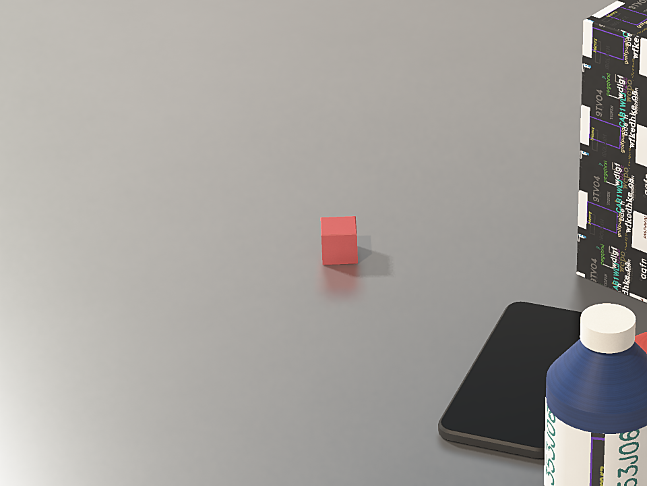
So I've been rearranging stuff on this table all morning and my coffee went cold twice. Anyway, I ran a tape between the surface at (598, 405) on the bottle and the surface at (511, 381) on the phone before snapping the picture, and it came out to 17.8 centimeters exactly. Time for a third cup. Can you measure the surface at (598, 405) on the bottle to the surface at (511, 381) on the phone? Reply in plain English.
Measured in 3D, the distance from the surface at (598, 405) on the bottle to the surface at (511, 381) on the phone is 17.8 centimeters.

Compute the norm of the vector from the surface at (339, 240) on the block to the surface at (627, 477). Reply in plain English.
The surface at (339, 240) on the block and the surface at (627, 477) are 35.1 centimeters apart.

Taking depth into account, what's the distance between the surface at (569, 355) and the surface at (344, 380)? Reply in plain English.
Going straight from the surface at (569, 355) to the surface at (344, 380) covers 21.8 centimeters.

